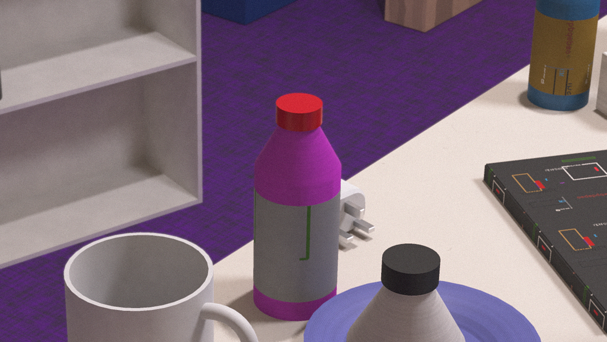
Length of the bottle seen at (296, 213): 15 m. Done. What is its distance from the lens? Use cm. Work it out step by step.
15 m can't be right, so I'll go by the picture.
True span ~ 15.5 cm
Edge pixels: (295, 321), (298, 93)
Span in pixels = sqrt((298 - 295)**2 + (321 - 93)**2) = 228 px
Focal length ~ 1570 px
Distance from the camera = focal length * true span / span in pixels = 1570 * 15.5 / 228 = 106.7 cm
